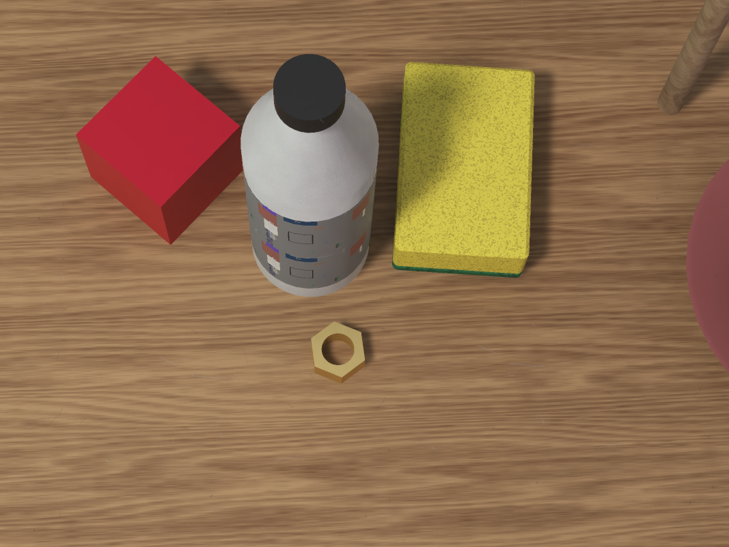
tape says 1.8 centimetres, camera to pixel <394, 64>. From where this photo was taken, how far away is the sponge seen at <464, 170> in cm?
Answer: Estimated at 83.4 centimetres.
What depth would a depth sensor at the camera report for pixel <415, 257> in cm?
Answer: I'd say 83.1 centimetres.
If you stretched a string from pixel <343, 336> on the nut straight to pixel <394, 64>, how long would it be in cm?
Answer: Around 16 centimetres.
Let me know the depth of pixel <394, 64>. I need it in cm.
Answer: That 1.8 centimetres doesn't fit this picture. I'd estimate 88.9 centimetres.
